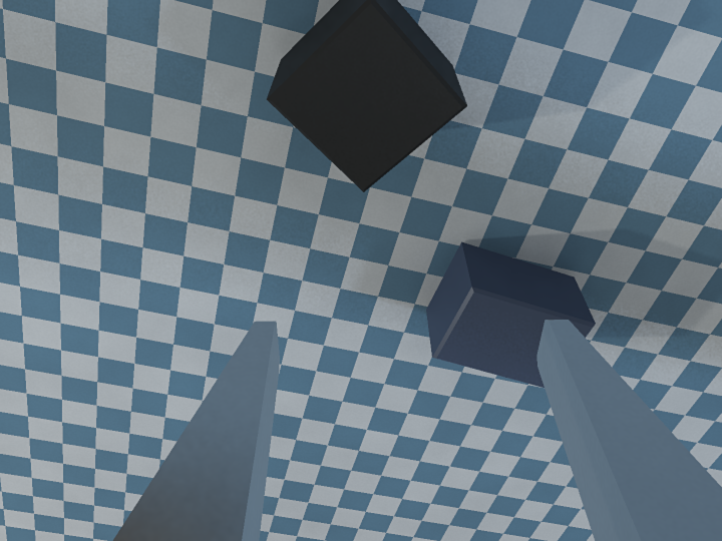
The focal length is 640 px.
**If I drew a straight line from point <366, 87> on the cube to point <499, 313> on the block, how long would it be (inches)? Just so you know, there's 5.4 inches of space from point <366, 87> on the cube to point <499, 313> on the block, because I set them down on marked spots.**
5.4 inches

